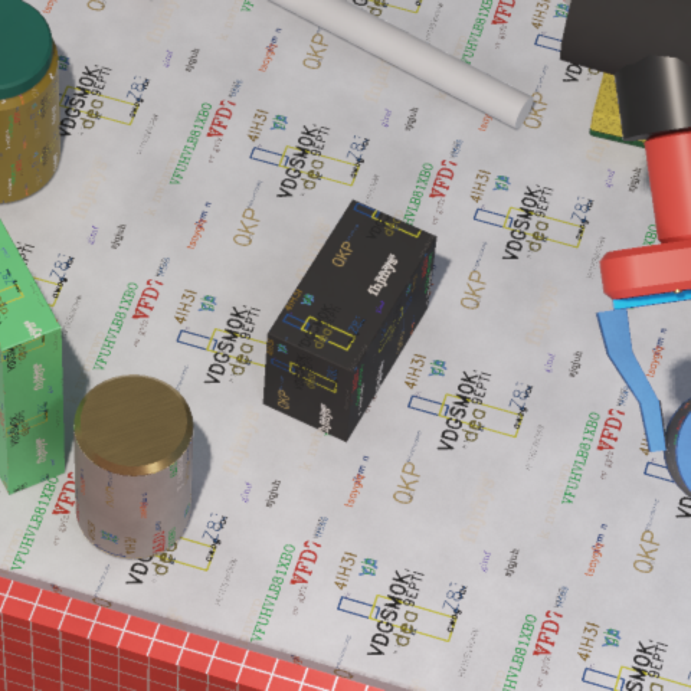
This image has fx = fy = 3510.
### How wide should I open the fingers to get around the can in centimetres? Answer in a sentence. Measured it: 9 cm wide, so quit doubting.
The span of the can from edge to edge is 9 cm.

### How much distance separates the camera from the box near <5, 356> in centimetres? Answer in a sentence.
Along the camera's viewing axis, the box near <5, 356> is 265 cm out.

